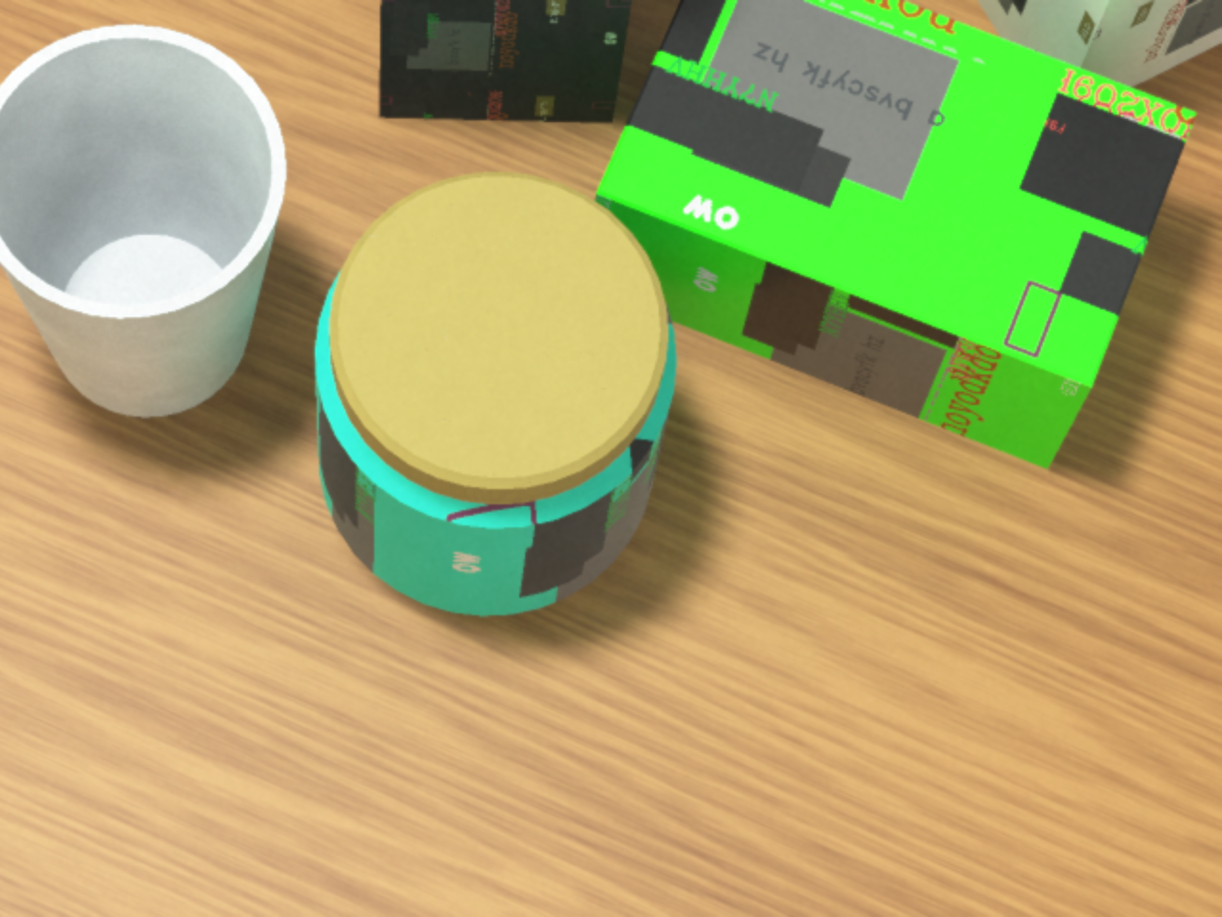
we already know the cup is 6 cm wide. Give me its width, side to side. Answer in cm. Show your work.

Physical span = 6.0 cm (given)
So the width is 6.0 cm.
